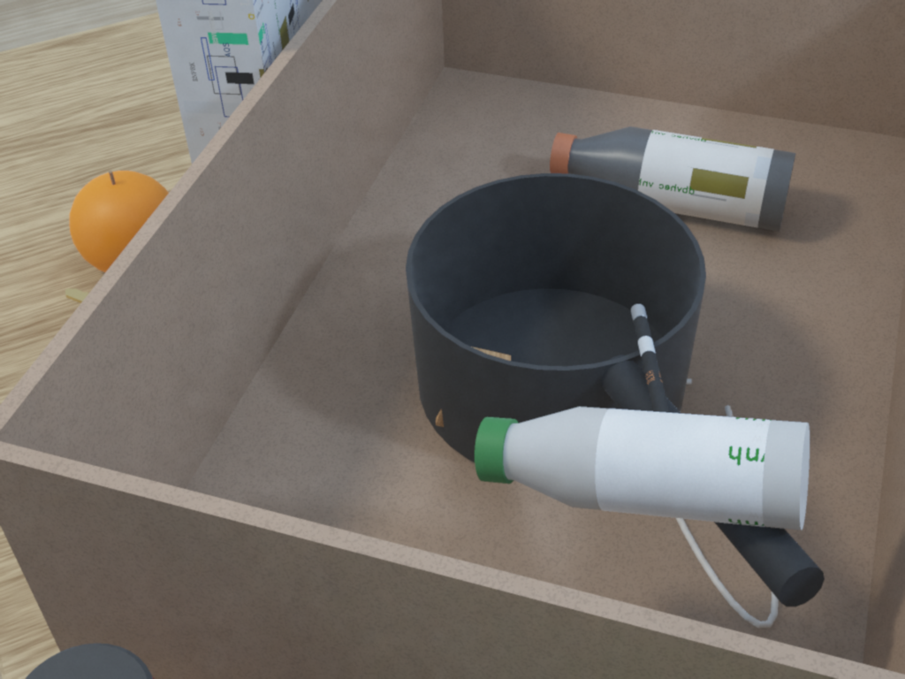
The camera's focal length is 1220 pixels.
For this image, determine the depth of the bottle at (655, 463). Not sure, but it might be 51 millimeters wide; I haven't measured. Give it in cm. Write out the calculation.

Actual size ≈ 4.4 cm
Opposite edges: (637, 513), (646, 411)
Apparent size = √((646 - 637)² + (513 - 411)²) = 102 px
Distance from the camera = focal length · actual size / apparent size = 1220 · 4.4 / 102 = 52.6 cm
